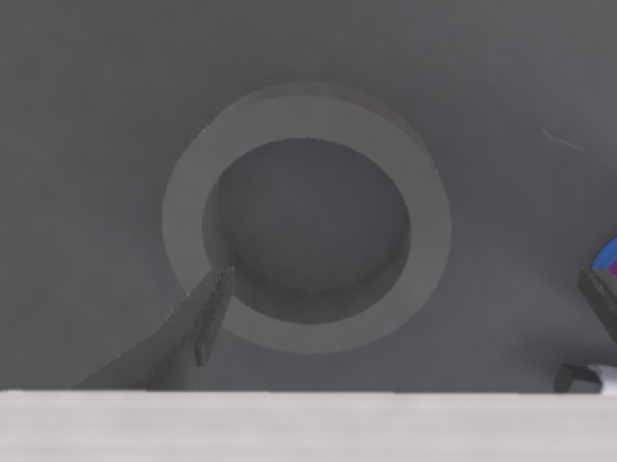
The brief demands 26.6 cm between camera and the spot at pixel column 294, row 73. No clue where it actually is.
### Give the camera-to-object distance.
About 19 cm

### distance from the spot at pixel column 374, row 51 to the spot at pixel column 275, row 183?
About 6.4 cm

